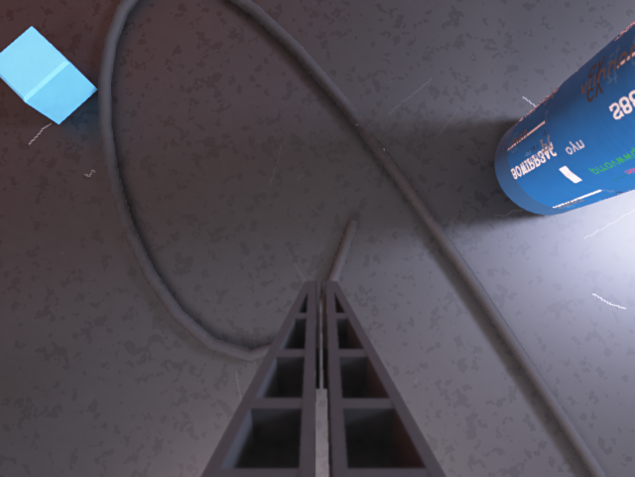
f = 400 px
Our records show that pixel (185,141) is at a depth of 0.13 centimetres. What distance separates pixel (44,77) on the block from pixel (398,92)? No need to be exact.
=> 17 centimetres.
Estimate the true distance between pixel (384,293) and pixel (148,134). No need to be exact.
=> 15 centimetres.
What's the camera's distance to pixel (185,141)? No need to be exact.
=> Roughly 21 centimetres. The 0.13 centimetres figure must have the wrong number or unit.
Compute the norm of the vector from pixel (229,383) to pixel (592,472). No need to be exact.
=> 17 centimetres.
